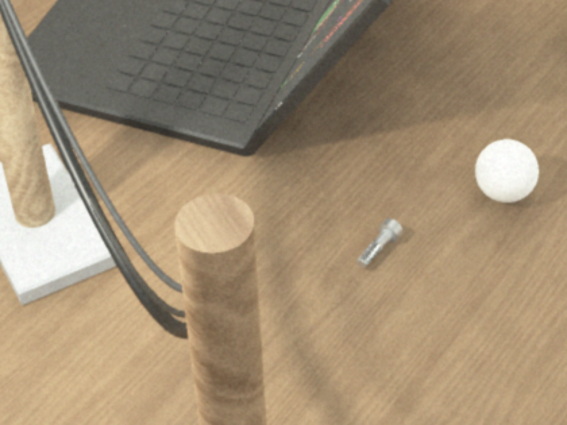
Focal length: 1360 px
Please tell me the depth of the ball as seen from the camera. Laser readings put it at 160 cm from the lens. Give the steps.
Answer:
Distance ~ 160.0 cm, as given
So the depth is 160.0 cm.
